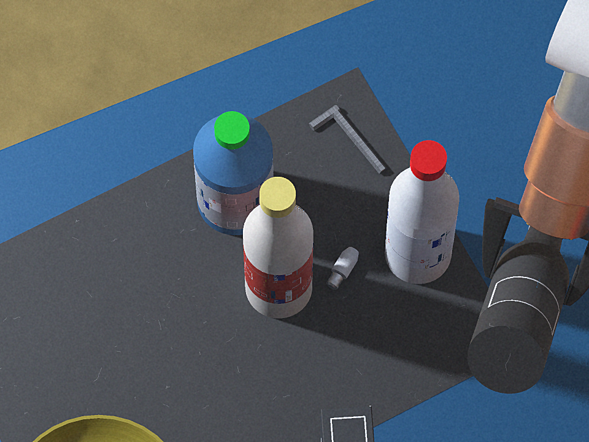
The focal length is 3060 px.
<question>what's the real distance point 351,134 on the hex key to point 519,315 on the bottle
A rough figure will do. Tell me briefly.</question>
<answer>About 0.5 metres.</answer>
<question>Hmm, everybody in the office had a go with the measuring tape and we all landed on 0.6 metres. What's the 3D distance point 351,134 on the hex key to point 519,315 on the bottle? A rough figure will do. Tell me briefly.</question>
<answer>Straight line: 0.6 metres.</answer>
